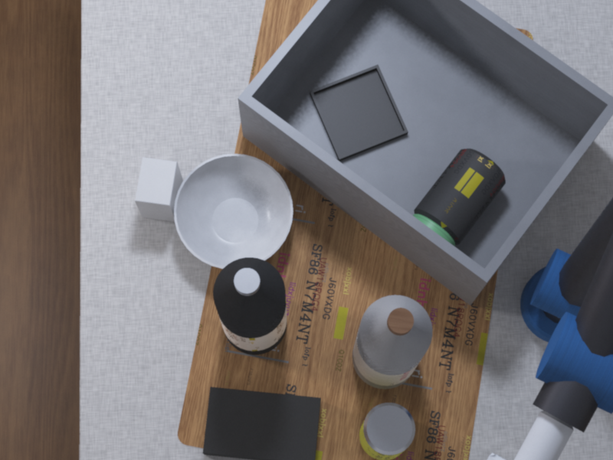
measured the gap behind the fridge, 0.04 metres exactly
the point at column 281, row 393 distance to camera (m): 1.86
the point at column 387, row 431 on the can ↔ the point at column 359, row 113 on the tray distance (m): 0.47
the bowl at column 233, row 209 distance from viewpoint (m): 1.92
